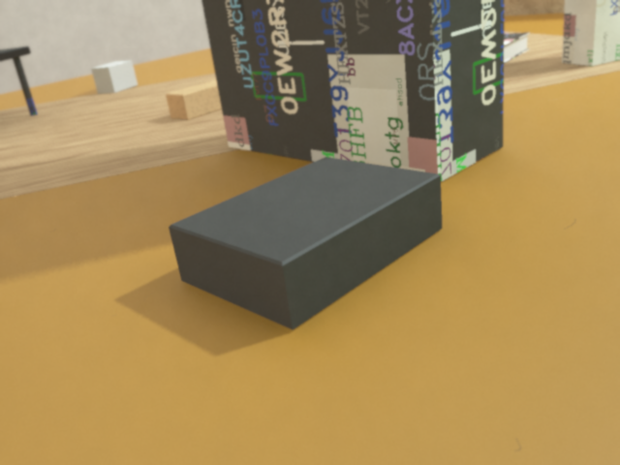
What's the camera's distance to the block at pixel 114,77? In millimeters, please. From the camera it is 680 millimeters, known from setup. 680 millimeters
